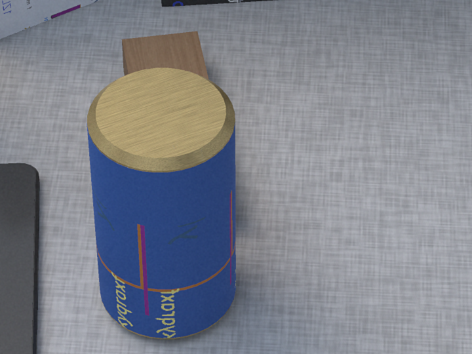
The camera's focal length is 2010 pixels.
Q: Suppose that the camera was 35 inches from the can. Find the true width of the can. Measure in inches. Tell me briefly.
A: 2.5 inches
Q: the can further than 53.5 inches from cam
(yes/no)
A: no
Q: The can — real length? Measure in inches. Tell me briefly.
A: 5.2 inches.
